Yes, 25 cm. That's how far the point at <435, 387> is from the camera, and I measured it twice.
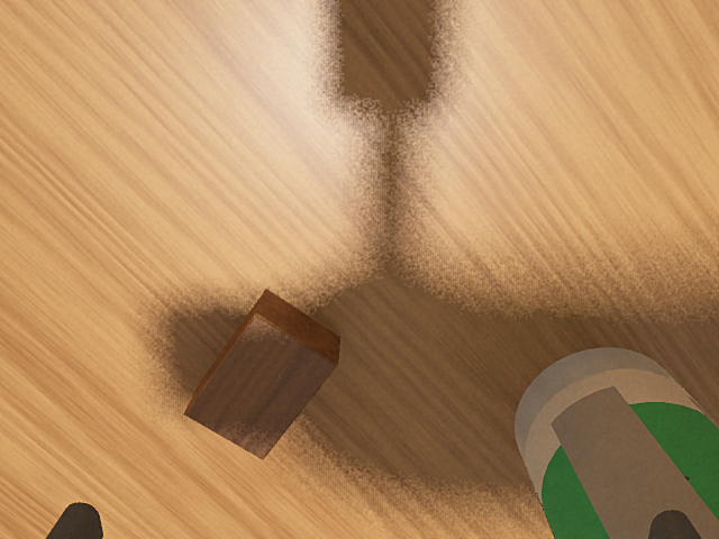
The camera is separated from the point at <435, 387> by 25 cm.
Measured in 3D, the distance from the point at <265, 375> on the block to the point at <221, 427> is 3 cm.
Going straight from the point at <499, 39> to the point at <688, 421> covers 14 cm.
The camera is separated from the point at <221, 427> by 23 cm.
